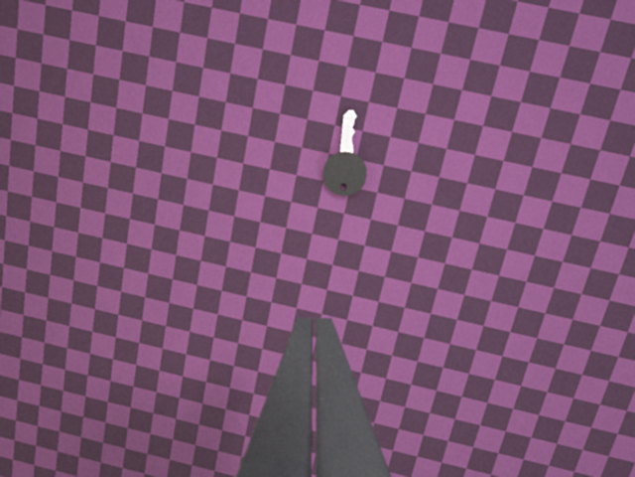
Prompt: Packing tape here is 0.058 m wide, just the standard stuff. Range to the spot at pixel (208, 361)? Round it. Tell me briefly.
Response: The distance between the lens and the spot at pixel (208, 361) is 0.3 m.

